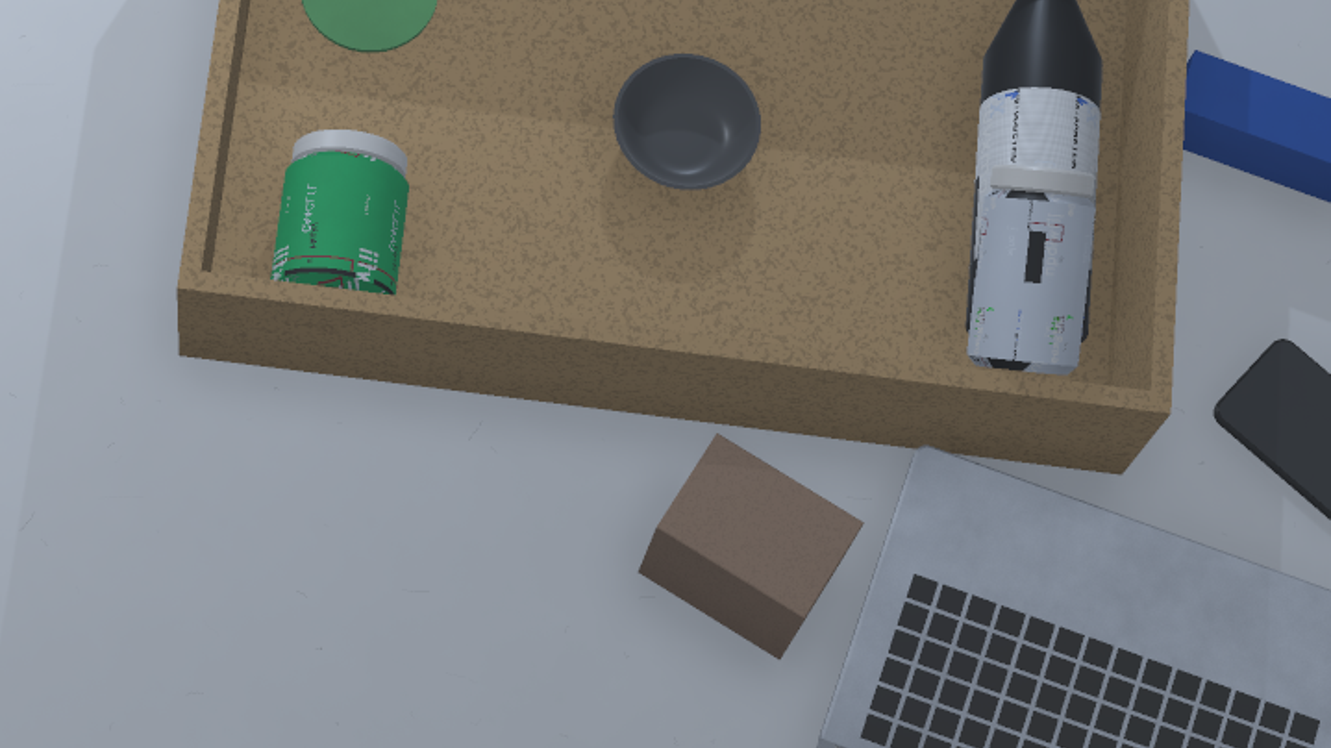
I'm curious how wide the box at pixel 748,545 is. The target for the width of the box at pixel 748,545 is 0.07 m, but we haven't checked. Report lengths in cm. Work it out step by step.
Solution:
Distance ≈ 207.1 cm
Edges: (675, 500), (821, 591)
Size in the image = √((821 − 675)² + (591 − 500)²) = 172 px
Focal length ≈ 3480 px
Real size = distance × size in the image ÷ focal length = 207.1 × 172 ÷ 3480 = 10.2 cm
